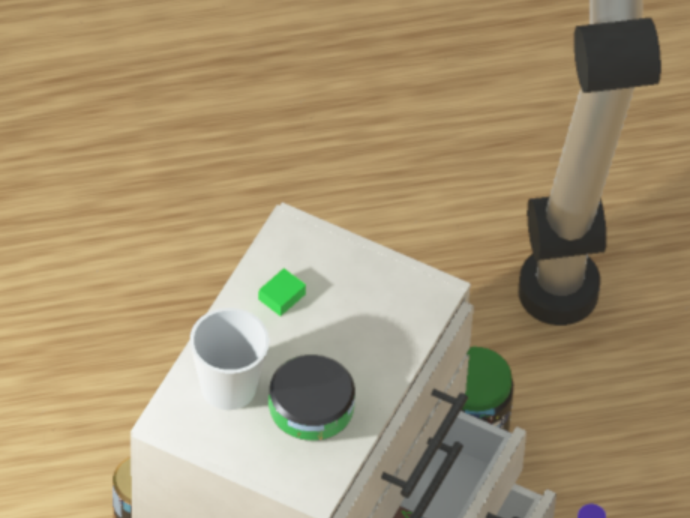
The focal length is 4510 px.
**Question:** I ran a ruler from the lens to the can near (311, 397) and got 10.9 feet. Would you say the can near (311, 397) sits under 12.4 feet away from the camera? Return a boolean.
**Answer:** True

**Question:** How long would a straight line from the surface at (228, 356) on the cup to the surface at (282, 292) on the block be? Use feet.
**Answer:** 0.2 feet

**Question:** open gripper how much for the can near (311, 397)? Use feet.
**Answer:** 0.2 feet

